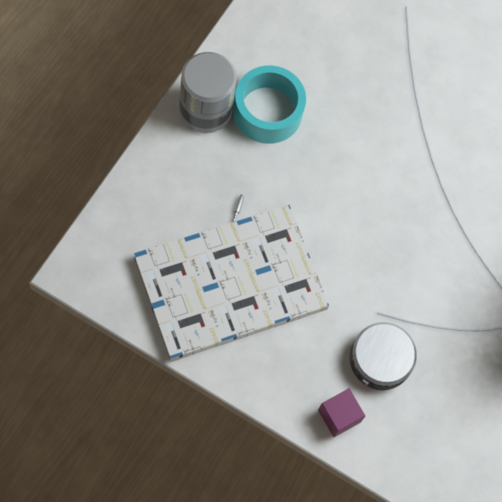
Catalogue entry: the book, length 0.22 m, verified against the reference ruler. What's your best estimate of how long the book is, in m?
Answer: 0.22 m.
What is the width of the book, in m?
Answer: 0.15 m
